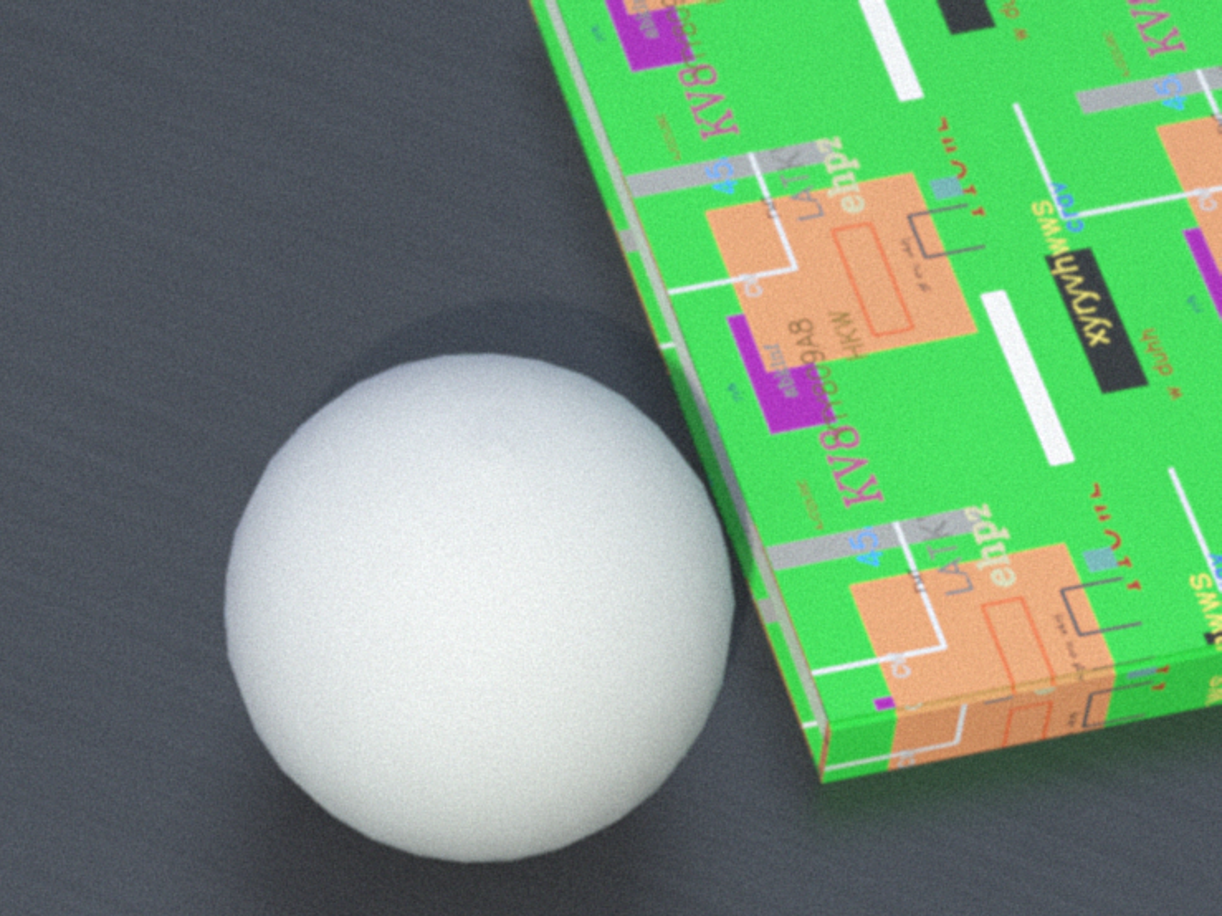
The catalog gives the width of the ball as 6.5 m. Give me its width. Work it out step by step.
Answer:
6.5 m can't be right, so I'll go by the picture.
Depth ≈ 87.5 cm
Opposite edges: (276, 759), (680, 456)
Span in pixels = √((680 − 276)² + (759 − 456)²) = 505 px
Focal length ≈ 6740 px
Actual span = depth × span in pixels / focal length = 87.5 × 505 / 6740 = 6.6 cm
